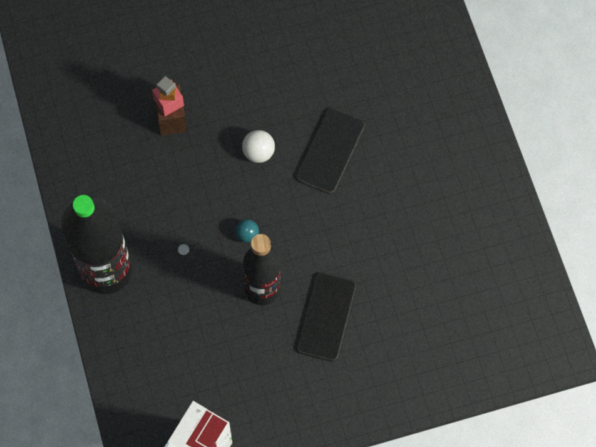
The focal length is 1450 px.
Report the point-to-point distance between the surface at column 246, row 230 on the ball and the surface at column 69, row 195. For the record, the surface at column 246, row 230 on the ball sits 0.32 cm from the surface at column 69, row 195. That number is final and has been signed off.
I think there's been a mix-up: it looks like 0.32 m, not 0.32 cm.
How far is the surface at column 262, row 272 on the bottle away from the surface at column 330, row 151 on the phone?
0.33 m
